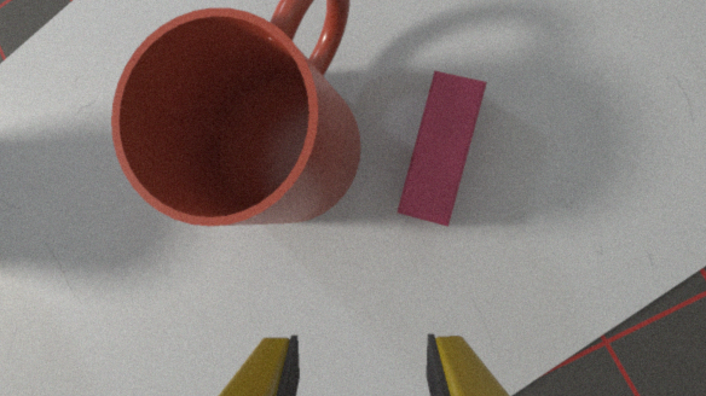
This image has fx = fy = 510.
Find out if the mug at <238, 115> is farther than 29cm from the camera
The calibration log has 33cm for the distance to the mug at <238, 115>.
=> Yes.
